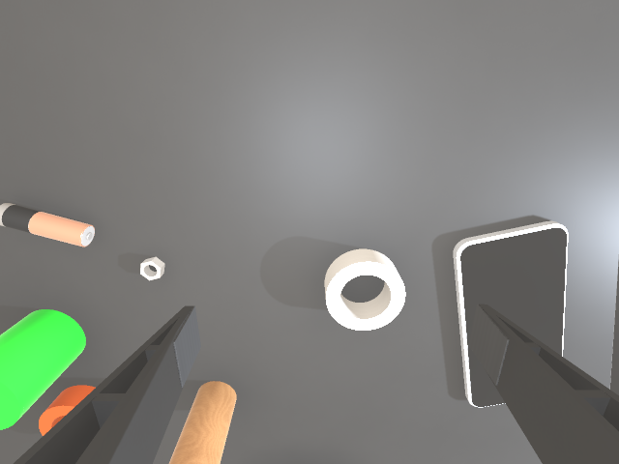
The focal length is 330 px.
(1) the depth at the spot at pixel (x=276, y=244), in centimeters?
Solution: 21.3 centimetres
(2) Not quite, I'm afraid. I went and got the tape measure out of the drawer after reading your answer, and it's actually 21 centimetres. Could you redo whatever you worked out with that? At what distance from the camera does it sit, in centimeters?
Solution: 21 centimetres
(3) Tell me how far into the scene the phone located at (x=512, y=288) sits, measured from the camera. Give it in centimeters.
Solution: 21.1 centimetres
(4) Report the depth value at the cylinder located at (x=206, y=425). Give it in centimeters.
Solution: 21.5 centimetres
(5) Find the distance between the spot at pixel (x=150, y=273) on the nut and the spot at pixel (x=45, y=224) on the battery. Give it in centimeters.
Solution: 6.3 centimetres
